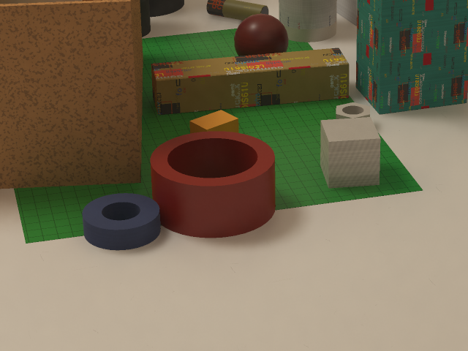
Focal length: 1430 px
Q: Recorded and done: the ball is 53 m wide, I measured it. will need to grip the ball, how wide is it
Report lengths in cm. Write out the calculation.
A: 53 m can't be right, so I'll go by the picture.
Distance from the camera ≈ 147.3 cm
Edge pixels: (235, 36), (286, 31)
Apparent size = √((286 − 235)² + (36 − 31)²) = 51 px
Actual size = distance from the camera × apparent size ÷ focal length = 147.3 × 51 ÷ 1430 = 5.3 cm
